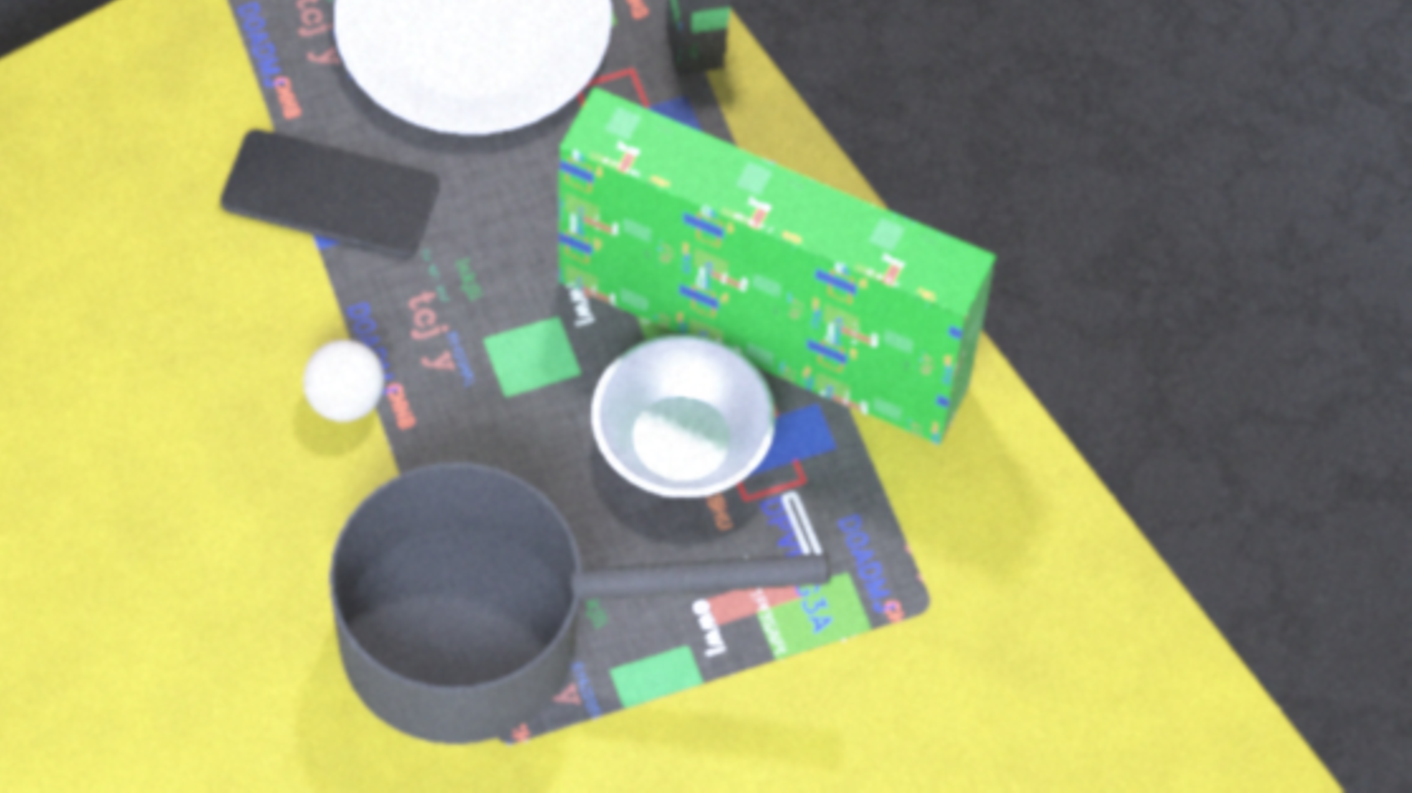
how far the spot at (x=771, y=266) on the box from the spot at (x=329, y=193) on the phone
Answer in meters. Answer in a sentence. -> It's about 0.37 m.
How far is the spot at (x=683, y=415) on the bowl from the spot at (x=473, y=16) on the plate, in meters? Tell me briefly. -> roughly 0.37 m
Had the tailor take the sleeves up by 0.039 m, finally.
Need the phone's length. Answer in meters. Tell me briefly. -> Roughly 0.15 m.
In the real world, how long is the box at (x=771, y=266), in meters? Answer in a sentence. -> It's 0.31 m long.
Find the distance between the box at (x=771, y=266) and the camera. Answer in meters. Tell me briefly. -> About 2.84 m.
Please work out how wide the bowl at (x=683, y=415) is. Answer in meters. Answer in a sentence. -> I'd estimate 0.13 m.
